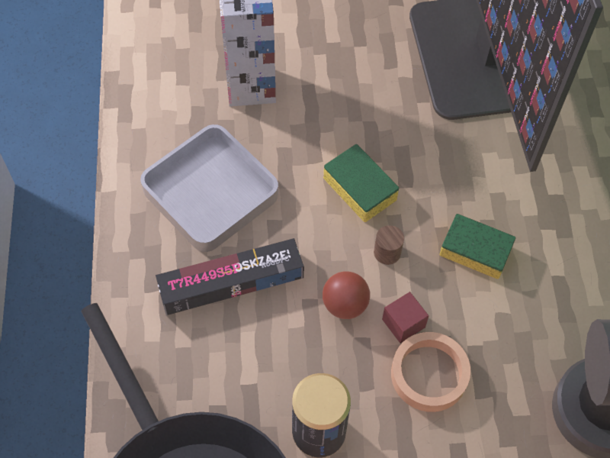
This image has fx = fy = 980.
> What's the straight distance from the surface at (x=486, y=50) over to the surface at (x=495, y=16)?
10 centimeters.
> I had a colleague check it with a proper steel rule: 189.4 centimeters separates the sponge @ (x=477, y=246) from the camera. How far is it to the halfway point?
94.7 centimeters.
